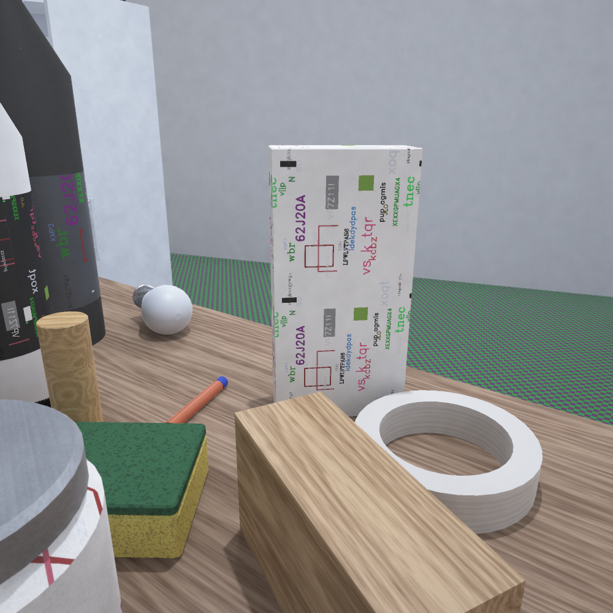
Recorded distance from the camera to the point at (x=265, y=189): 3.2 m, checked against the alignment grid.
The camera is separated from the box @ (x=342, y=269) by 0.33 m.
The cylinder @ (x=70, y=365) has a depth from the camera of 0.29 m.
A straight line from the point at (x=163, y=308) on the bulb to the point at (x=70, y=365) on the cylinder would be 0.19 m long.
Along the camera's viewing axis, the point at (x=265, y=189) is 3.2 m out.
